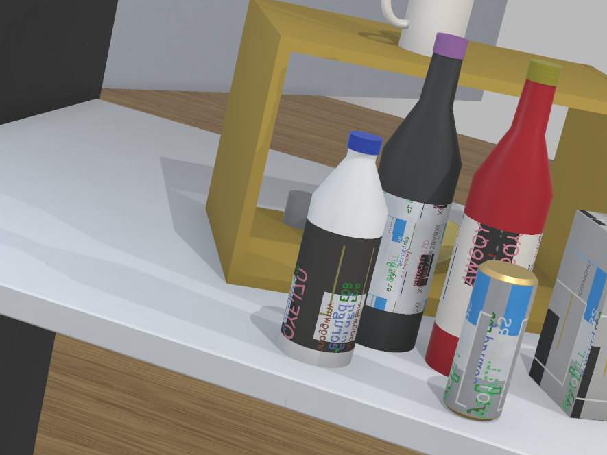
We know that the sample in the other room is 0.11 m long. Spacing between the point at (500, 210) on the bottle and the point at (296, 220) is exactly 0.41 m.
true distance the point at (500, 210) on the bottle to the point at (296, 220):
0.41 m
